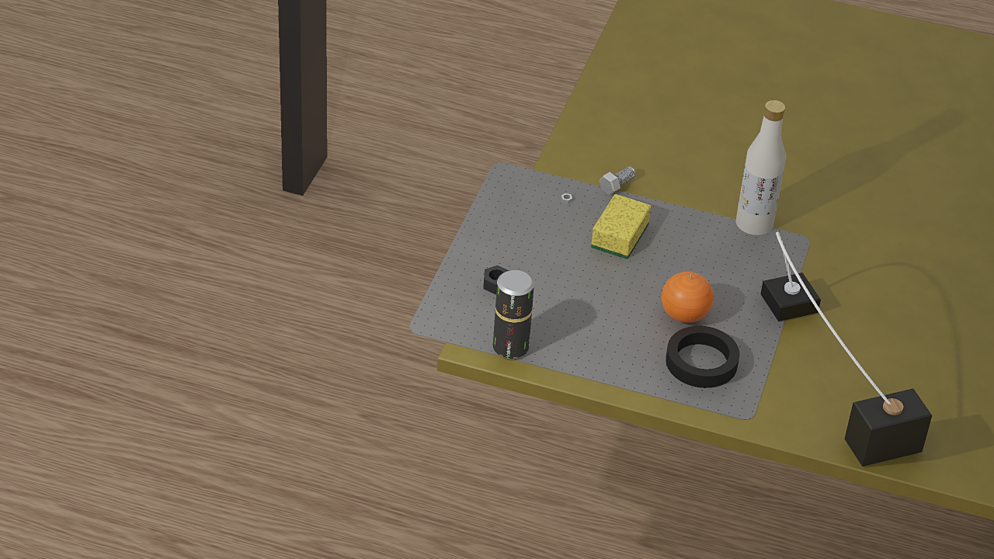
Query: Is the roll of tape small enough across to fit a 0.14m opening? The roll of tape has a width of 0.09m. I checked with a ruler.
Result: yes
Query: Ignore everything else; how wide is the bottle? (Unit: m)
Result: roughly 0.05m
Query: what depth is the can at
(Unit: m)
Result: roughly 2.56m
